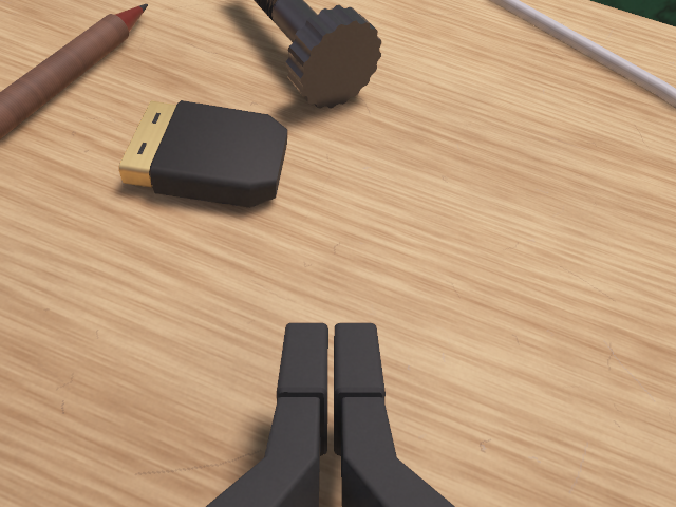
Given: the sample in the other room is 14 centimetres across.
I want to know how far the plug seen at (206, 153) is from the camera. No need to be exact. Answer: ~13 centimetres.
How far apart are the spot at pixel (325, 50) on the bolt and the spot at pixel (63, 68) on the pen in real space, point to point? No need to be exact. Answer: ~8 centimetres.
